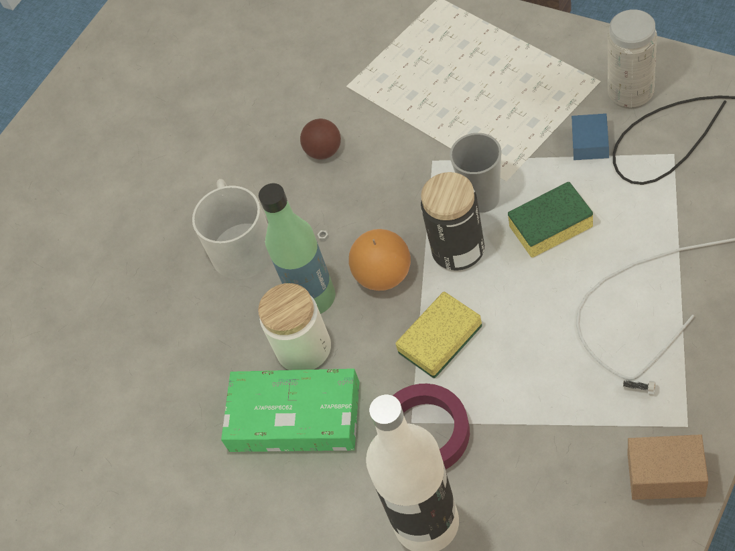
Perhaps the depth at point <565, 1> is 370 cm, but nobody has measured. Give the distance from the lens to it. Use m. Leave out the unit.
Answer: 2.92
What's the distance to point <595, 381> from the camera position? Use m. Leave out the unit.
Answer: 1.43
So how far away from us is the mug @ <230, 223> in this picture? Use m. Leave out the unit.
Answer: 1.63
